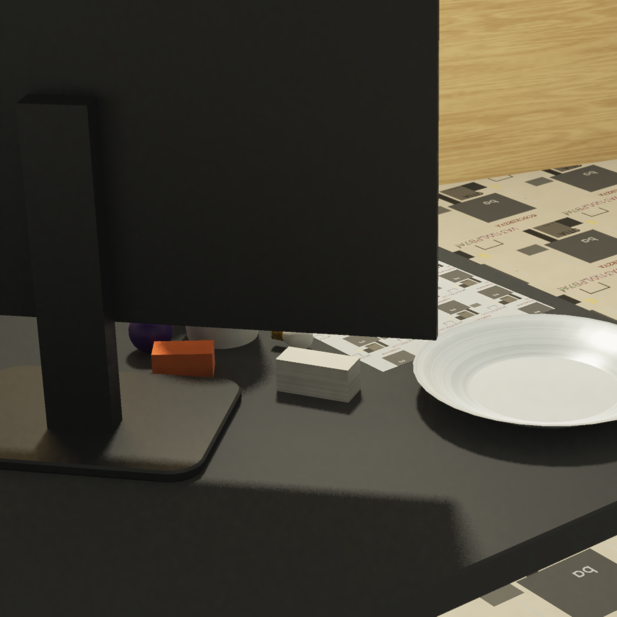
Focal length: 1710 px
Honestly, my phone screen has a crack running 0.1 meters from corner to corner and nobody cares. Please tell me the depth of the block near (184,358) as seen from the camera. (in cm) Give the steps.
Physical span ≈ 3.2 cm
Edges: (182, 340), (182, 375)
Span in pixels = 375 - 340 = 35 px
Distance from the camera = focal length · physical span / span in pixels = 1710 · 3.2 / 35 = 156.3 cm
